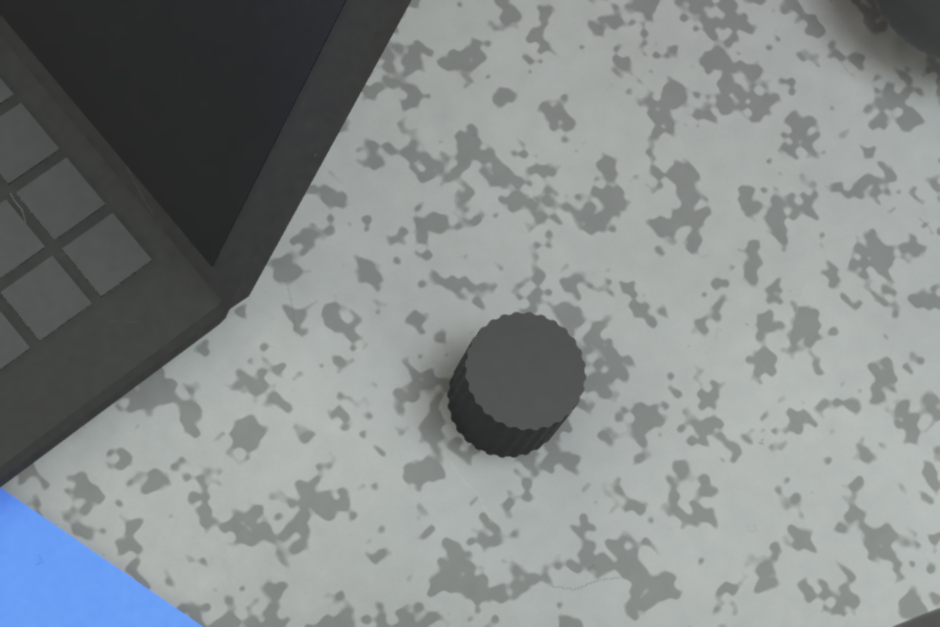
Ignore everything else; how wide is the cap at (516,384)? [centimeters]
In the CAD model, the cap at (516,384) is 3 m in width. I think there's been a mix-up: it looks like 3 cm, not 3 m.
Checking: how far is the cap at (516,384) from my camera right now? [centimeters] Approximately 52 cm.
